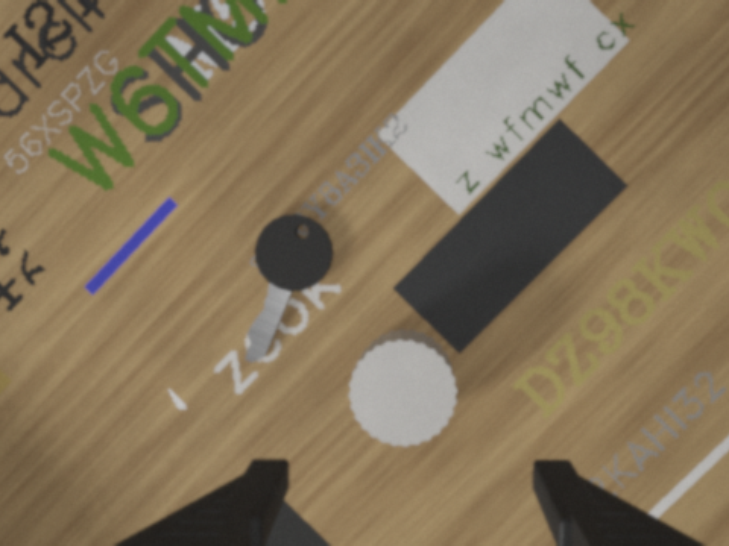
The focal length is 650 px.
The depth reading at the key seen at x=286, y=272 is 19.3 centimeters.
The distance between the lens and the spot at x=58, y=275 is 20.3 centimeters.
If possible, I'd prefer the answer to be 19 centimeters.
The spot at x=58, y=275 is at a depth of 20.3 centimeters.
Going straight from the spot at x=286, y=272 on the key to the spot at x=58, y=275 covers 7.1 centimeters.
